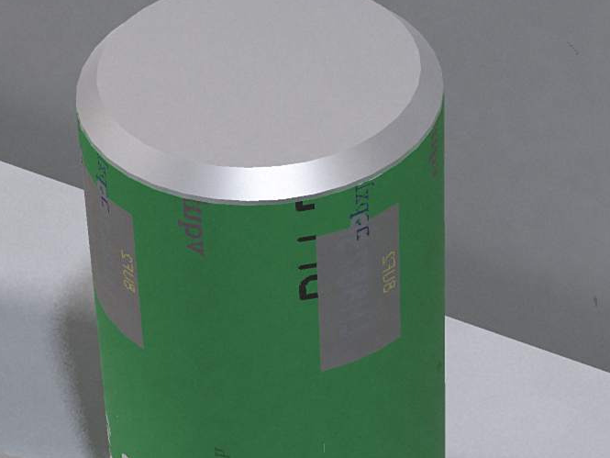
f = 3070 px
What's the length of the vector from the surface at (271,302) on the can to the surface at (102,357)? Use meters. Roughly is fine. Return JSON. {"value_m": 0.05}
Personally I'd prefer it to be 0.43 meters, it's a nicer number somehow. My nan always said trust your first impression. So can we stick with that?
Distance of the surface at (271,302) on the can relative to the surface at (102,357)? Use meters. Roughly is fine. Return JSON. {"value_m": 0.05}
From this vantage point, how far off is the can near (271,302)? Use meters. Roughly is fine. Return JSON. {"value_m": 0.54}
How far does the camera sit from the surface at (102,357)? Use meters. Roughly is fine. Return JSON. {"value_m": 0.58}
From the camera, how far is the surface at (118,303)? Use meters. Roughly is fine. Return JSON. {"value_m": 0.56}
